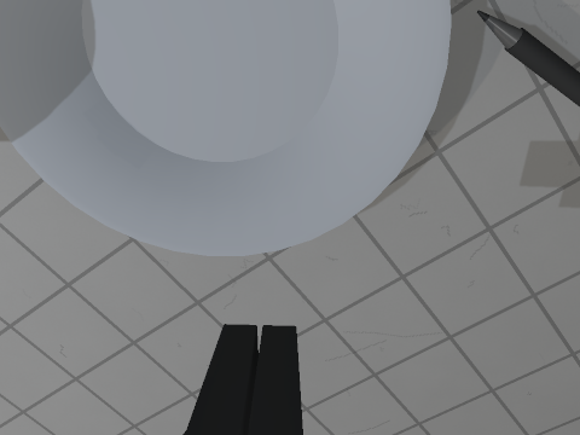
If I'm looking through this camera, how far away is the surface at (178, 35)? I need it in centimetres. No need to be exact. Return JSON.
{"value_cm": 17}

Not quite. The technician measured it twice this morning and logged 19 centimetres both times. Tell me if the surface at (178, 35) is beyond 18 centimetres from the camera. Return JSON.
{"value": true}

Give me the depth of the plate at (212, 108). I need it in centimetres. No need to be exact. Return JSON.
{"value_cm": 20}

